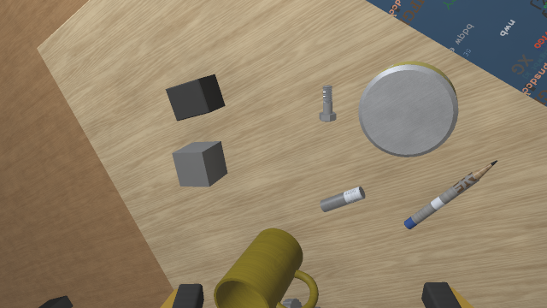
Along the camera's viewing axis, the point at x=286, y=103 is 414 millimeters out.
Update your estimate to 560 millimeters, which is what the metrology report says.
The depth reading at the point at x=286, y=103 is 560 millimeters.
